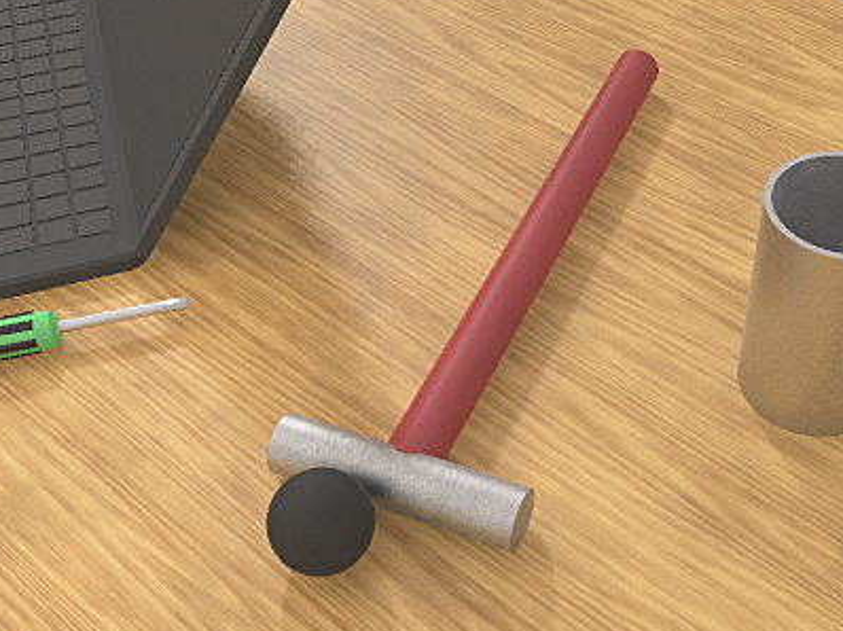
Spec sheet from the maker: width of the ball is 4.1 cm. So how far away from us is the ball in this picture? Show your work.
Real size = 4.1 cm (as stated)
Edge pixels: (265, 523), (373, 523)
Size in the image = 373 - 265 = 108 px
Focal length ~ 1320 px
Depth = focal length * real size / size in the image = 1320 * 4.1 / 108 = 50.1 cm
